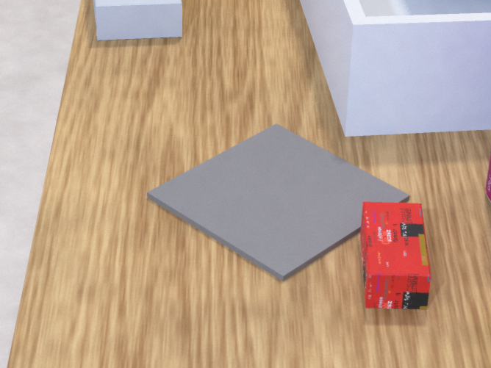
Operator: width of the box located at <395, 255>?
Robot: 3.3 cm or so.
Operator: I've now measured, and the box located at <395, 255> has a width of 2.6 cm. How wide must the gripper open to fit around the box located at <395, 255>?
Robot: 2.6 cm wide.
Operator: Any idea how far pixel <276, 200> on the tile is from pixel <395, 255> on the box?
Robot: Straight line: 7.5 cm.
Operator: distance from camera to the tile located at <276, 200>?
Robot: 58.5 cm.
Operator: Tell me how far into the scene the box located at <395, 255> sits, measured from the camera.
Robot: The depth is 53.3 cm.
